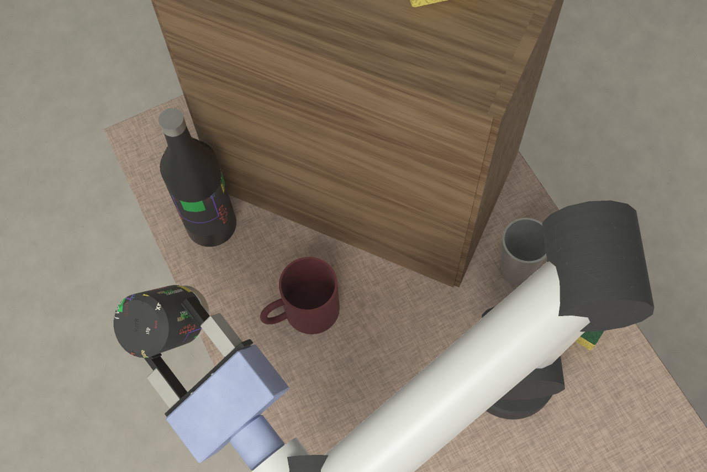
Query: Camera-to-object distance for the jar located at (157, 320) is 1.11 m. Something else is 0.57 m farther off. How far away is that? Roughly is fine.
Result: 1.68 m
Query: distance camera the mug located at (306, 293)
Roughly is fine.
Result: 1.55 m
